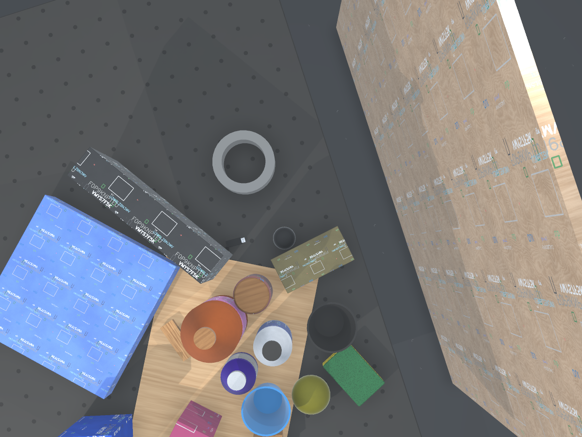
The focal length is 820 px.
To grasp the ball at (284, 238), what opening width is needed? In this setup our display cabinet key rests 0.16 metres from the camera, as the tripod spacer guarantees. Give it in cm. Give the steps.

Distance ≈ 141.5 cm
Edge pixels: (276, 246), (292, 230)
Size in the image = sqrt((292 - 276)^2 + (246 - 230)^2) = 23 px
Real size = distance * size in the image / focal length = 141.5 * 23 / 820 = 4.0 cm
